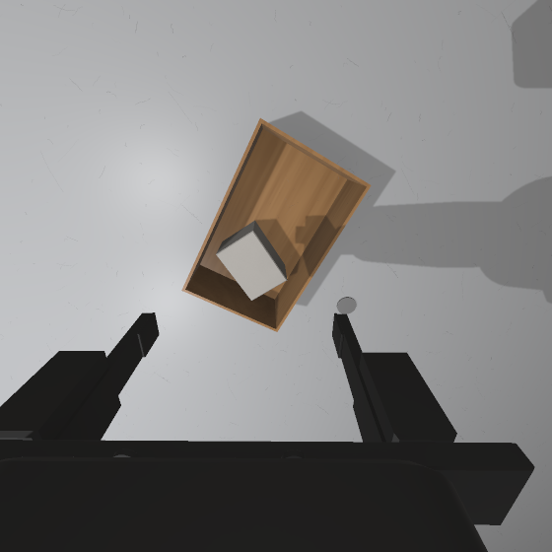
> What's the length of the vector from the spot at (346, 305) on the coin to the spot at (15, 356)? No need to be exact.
approximately 34 centimetres
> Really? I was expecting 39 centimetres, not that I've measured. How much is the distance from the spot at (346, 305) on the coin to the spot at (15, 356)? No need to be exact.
approximately 34 centimetres
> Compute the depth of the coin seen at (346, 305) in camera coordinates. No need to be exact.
approximately 28 centimetres
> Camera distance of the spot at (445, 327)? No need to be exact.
approximately 30 centimetres
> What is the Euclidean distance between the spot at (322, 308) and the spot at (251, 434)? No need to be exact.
approximately 19 centimetres
